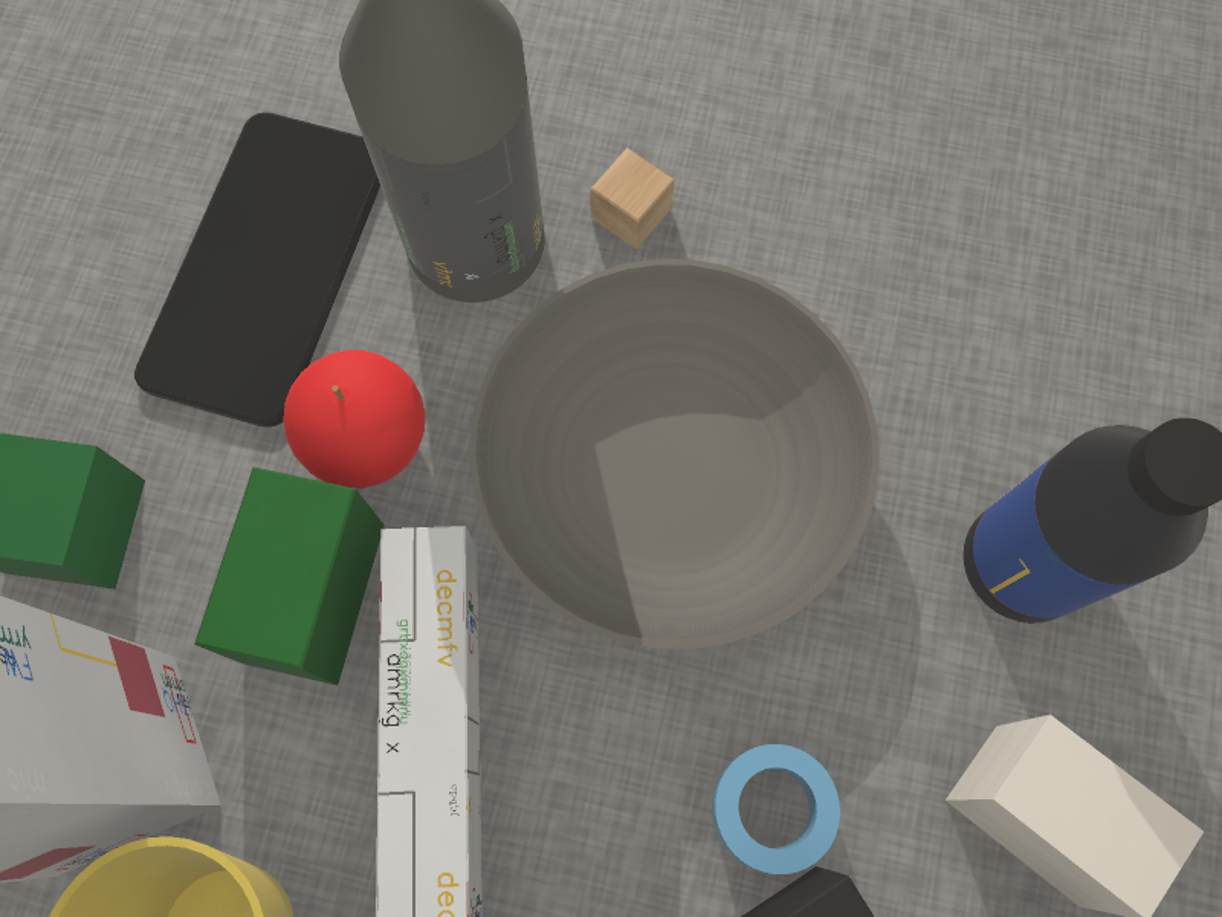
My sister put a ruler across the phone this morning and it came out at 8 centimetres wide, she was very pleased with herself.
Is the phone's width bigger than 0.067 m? Yep
